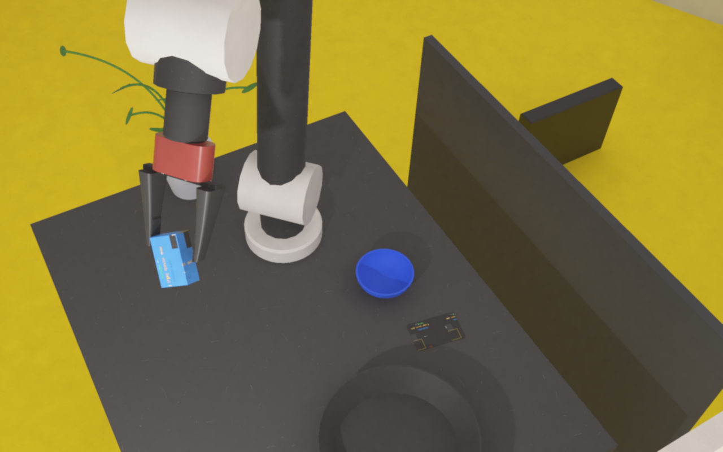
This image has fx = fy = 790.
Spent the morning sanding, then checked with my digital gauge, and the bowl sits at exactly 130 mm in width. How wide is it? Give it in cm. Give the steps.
Real size = 13.0 cm (given)
So the width is 13.0 cm.
